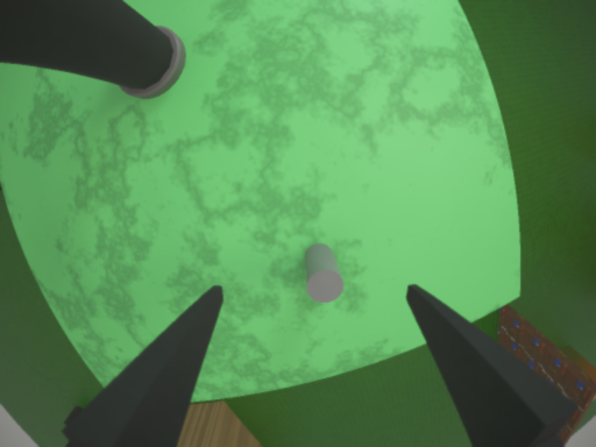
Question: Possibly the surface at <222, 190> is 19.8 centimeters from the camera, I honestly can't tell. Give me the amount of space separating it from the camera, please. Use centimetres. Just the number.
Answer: 30.4

